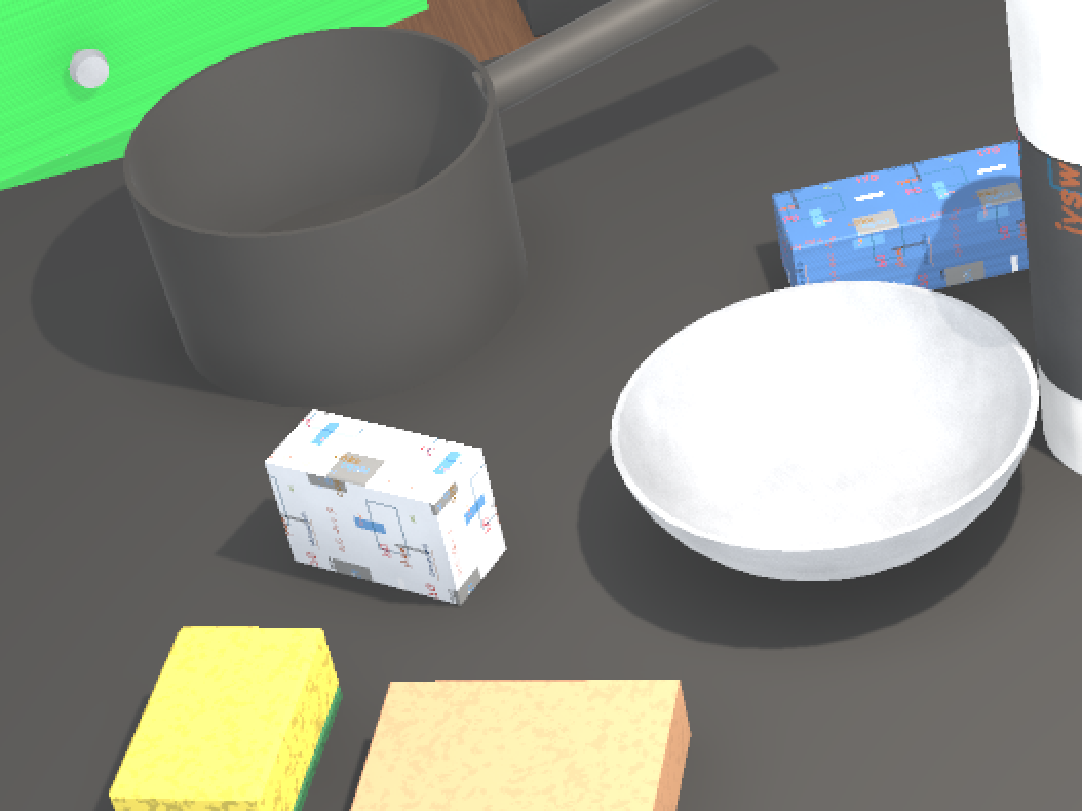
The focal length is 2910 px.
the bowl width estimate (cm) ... 16.8
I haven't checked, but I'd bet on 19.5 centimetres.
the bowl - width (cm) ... 16.8
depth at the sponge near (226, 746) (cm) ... 108.6
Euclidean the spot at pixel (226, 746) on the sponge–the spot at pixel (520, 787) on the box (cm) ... 11.6
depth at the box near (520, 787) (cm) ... 105.6
